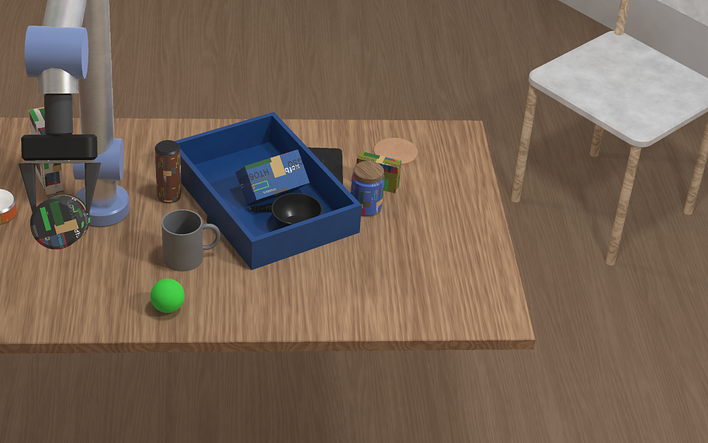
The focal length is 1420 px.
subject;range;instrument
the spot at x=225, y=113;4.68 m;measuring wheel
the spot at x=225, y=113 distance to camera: 4.68 m
